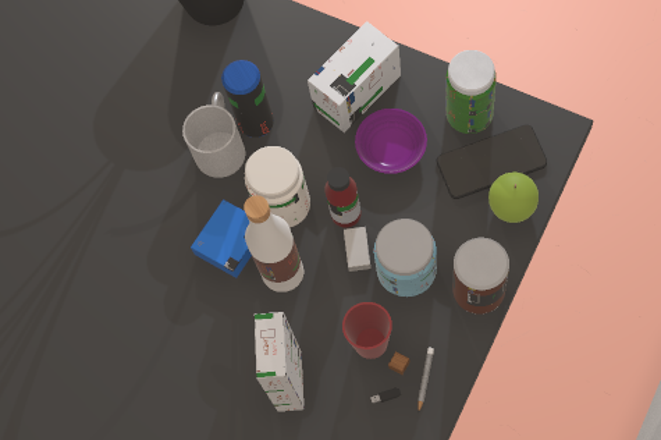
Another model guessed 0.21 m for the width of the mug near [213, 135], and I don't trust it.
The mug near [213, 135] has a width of 0.08 m.
